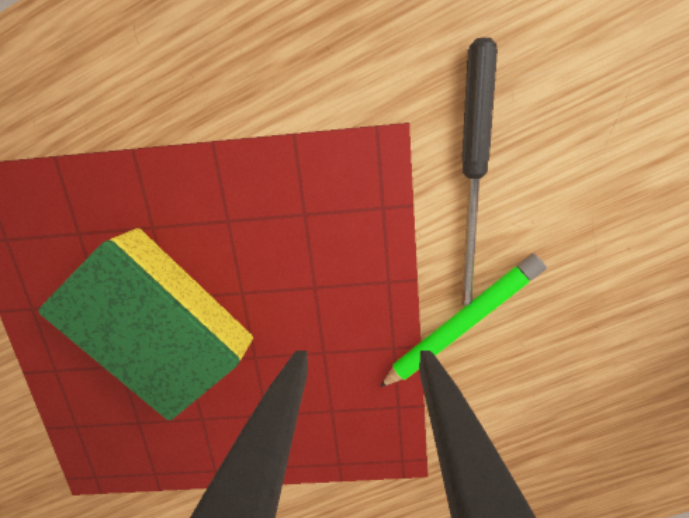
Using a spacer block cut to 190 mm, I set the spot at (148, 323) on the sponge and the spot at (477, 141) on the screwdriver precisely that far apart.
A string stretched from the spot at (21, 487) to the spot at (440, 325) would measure 318 mm.
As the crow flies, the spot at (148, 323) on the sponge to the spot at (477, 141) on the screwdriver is 190 mm.
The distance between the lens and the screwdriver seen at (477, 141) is 195 mm.
